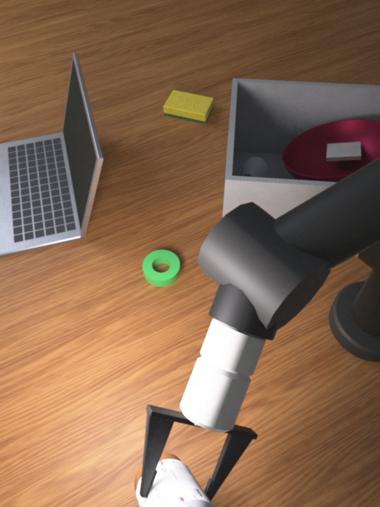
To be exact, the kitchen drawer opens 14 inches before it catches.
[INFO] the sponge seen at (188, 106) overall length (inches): 4
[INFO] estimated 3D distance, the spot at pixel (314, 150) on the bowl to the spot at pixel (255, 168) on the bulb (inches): 5
